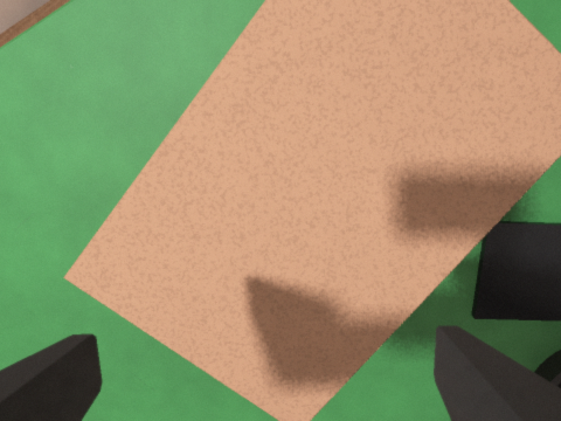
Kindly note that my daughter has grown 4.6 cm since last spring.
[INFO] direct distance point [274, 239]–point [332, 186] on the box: 3.6 cm
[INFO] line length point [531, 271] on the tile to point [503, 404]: 24.4 cm
